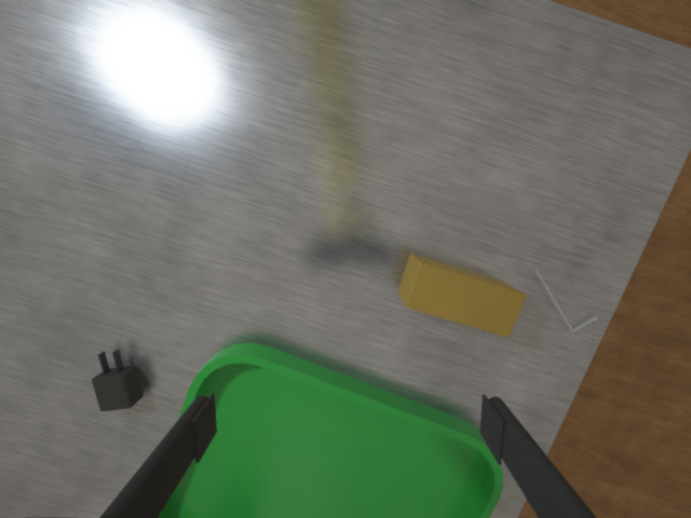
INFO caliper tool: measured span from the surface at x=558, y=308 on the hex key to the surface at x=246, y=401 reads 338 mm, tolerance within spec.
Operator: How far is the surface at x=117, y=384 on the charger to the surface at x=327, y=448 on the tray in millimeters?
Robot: 228 mm
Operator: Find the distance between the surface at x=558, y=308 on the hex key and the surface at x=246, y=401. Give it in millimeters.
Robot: 338 mm
